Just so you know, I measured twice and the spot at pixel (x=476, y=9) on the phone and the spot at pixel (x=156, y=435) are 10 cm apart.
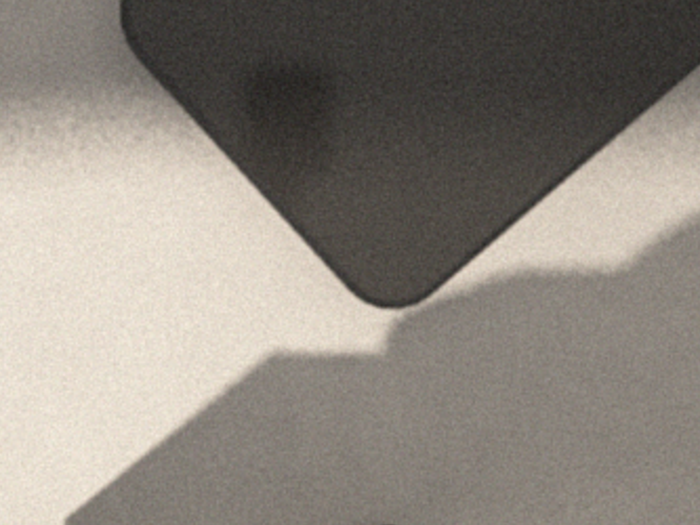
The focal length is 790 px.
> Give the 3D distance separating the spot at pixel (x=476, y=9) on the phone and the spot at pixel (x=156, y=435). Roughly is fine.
10 cm
